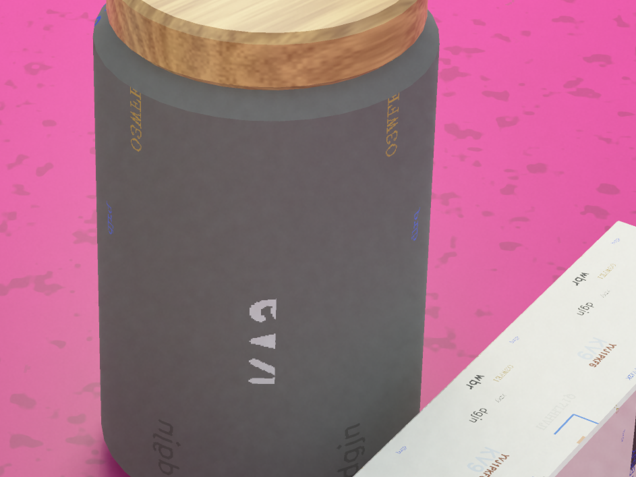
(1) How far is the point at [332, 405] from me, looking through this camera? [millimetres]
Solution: 702 millimetres
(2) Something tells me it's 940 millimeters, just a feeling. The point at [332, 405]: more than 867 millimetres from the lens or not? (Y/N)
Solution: N
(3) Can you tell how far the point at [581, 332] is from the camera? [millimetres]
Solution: 718 millimetres
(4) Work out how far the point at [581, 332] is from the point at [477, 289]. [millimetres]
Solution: 99 millimetres
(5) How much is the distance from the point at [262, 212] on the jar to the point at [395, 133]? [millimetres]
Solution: 36 millimetres
